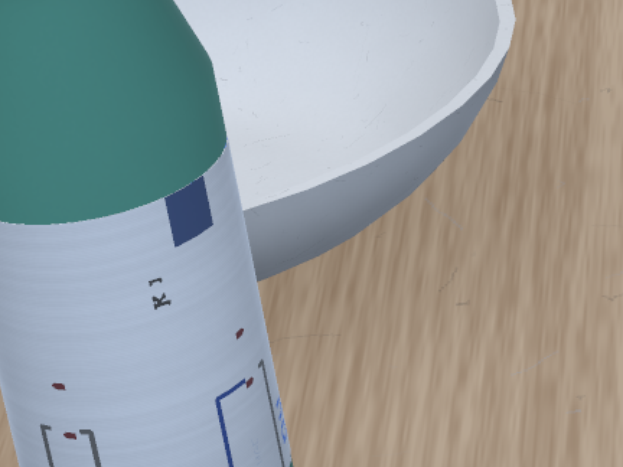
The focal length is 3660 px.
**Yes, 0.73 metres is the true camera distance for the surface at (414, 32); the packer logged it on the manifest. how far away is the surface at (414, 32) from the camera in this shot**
0.73 metres

